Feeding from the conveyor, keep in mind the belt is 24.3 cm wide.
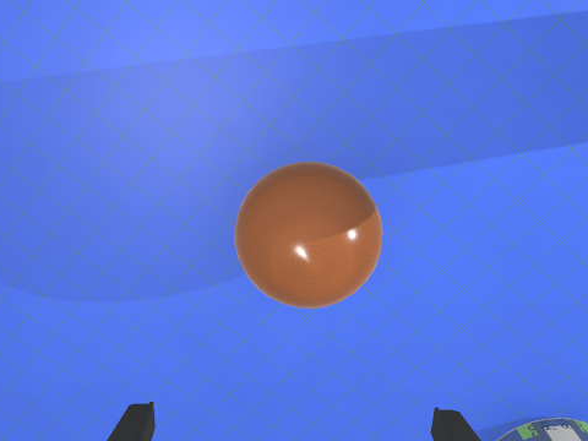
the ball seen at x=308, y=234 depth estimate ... 20.6 cm
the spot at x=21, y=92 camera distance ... 24.5 cm
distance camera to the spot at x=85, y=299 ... 28.4 cm
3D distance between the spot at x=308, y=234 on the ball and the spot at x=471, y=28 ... 12.5 cm
